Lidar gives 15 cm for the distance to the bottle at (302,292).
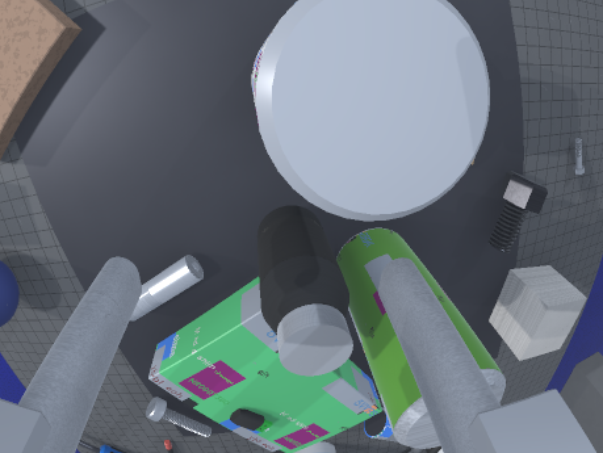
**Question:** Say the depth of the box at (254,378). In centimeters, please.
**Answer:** Depth: 23.5 cm.

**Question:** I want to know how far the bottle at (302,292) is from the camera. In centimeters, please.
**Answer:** The depth is 15 cm.

